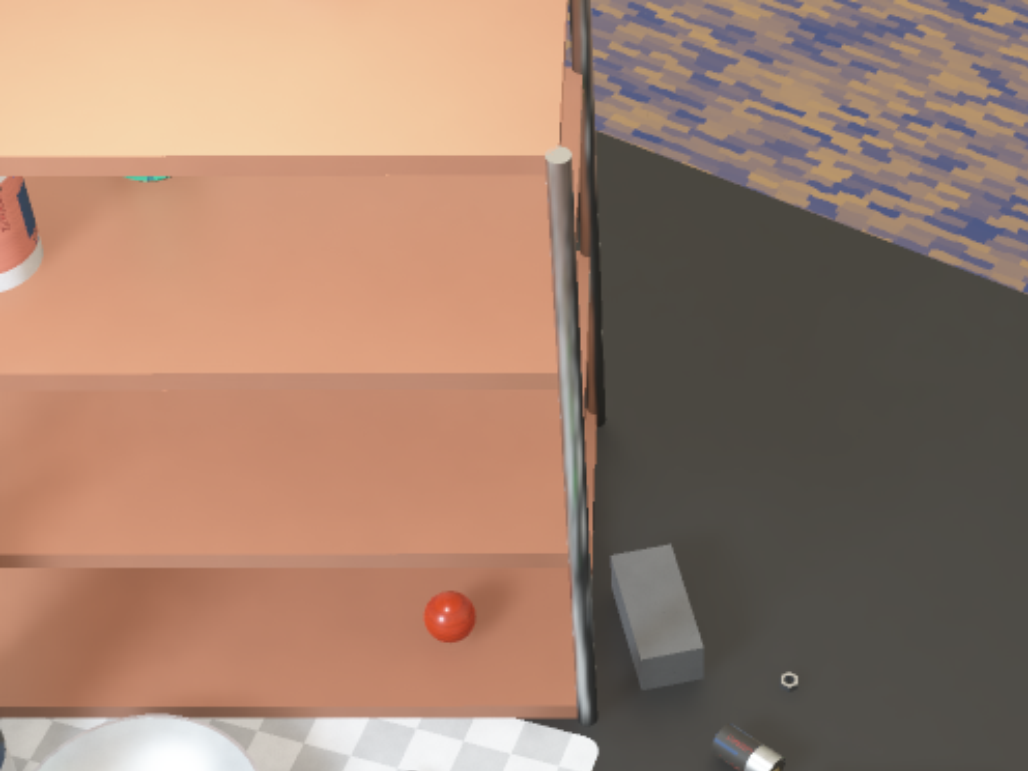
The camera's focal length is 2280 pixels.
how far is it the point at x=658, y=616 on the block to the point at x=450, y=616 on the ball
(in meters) 0.16
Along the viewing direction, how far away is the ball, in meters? 1.72
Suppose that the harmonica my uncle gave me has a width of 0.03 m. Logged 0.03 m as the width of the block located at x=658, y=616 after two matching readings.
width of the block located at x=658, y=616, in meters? 0.03
